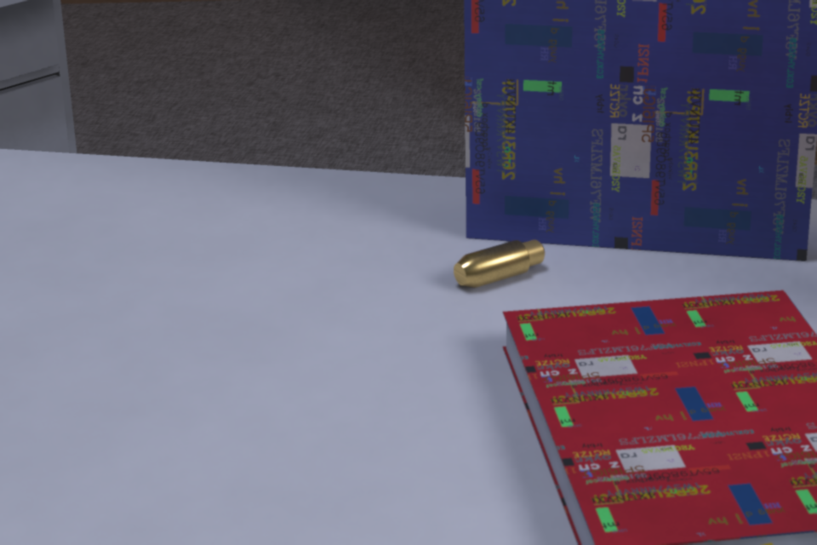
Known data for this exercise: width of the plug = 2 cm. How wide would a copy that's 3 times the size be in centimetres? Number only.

6

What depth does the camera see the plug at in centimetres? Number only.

107.2

